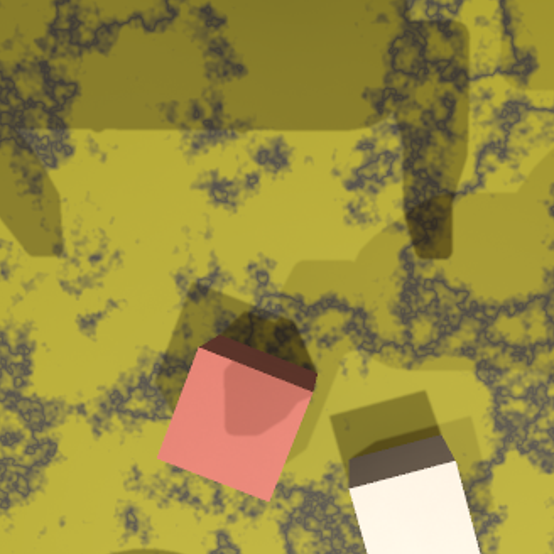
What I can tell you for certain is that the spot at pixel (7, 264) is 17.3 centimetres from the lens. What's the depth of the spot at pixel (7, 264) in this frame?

Based on your figure, 17.3 centimetres.

